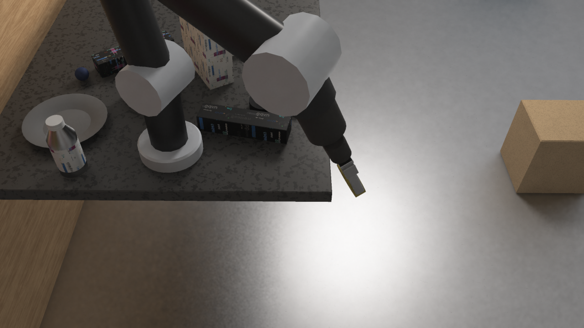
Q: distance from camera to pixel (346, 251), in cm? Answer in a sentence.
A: The range from the camera to pixel (346, 251) is 182.6 cm.
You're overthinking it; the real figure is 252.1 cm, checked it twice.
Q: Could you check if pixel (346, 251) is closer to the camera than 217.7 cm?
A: no
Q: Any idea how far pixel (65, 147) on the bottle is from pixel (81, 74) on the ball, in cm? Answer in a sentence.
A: In the real scene, pixel (65, 147) on the bottle and pixel (81, 74) on the ball are separated by 42.3 cm, point to point.
